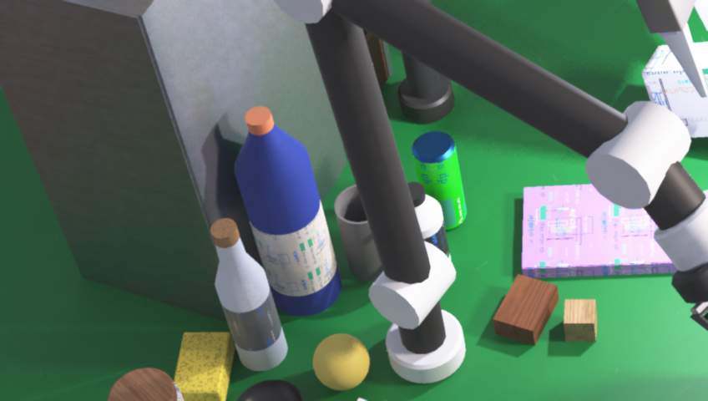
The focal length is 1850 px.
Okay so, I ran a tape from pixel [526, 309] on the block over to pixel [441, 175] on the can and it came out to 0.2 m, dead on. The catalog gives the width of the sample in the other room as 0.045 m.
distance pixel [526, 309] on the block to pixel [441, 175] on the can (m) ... 0.2
